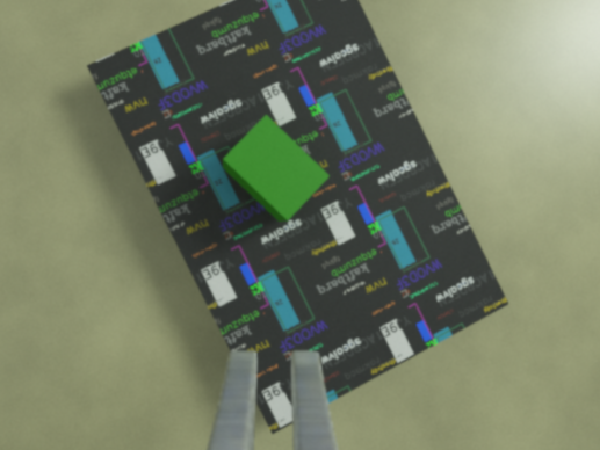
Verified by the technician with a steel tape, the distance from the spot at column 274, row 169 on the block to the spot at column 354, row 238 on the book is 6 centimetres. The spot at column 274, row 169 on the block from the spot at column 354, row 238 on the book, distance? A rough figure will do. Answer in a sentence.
The straight-line distance between the spot at column 274, row 169 on the block and the spot at column 354, row 238 on the book is 6 centimetres.
